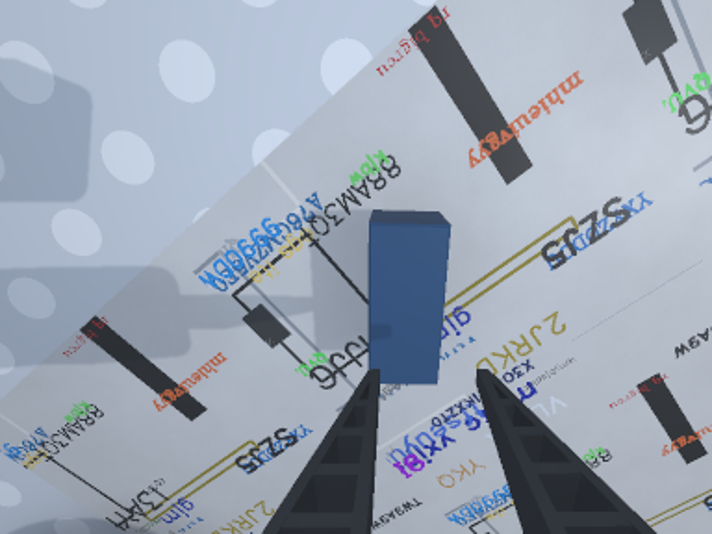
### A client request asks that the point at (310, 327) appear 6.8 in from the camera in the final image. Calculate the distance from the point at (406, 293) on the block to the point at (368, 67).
3.7 in

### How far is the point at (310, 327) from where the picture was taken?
7.3 in

